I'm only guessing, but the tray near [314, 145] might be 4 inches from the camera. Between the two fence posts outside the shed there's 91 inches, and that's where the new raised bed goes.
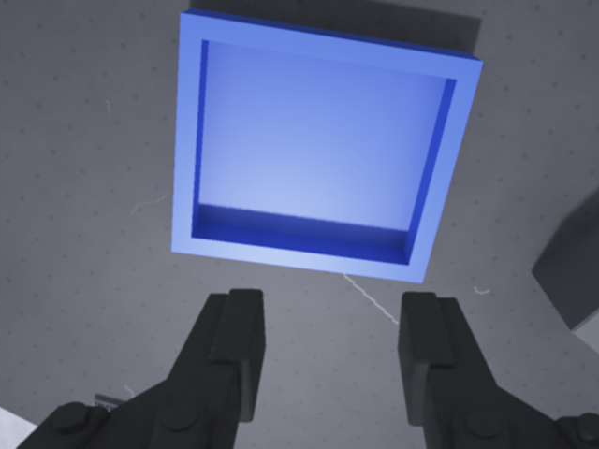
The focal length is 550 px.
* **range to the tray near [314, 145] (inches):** 7.9
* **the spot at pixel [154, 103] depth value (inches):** 7.8
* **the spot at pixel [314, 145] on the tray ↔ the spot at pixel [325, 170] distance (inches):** 0.4
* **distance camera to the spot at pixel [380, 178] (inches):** 8.1
